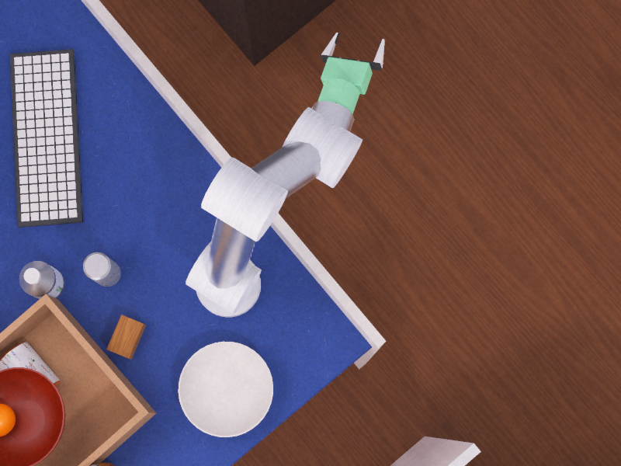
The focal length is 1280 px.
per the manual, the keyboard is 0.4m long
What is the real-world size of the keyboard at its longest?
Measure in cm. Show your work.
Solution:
Actual size = 40.0 cm, as given
So the length is 40.0 cm.
